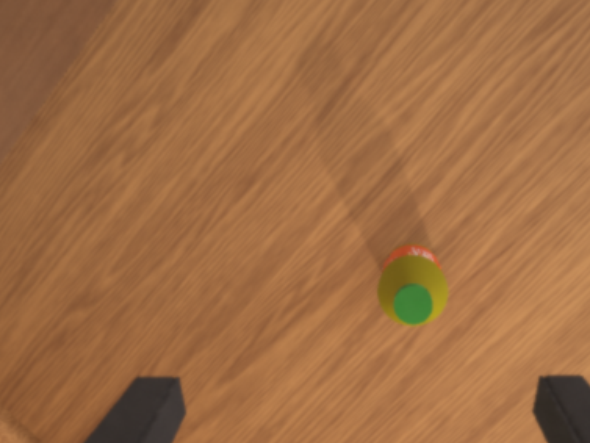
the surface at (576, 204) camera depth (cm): 47.1
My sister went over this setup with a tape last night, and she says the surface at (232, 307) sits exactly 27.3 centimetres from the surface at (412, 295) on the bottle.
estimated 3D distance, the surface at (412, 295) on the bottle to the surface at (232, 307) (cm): 27.3
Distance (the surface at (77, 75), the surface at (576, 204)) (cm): 56.7
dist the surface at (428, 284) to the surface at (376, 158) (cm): 18.8
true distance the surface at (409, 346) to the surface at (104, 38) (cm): 48.3
